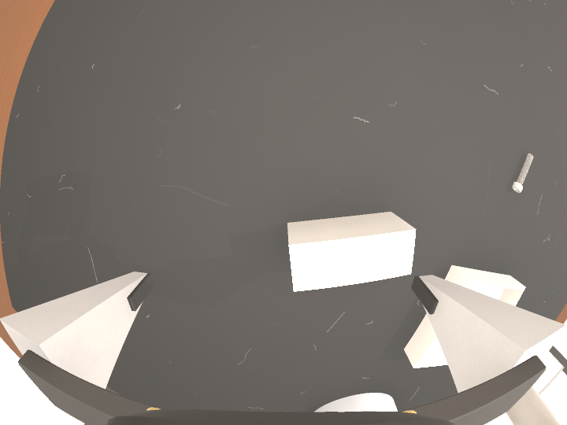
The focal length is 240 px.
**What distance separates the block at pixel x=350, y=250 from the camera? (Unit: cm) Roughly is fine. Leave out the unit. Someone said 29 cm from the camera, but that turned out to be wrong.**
11

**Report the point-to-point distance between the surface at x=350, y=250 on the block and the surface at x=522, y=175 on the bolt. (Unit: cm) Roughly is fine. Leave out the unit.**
16

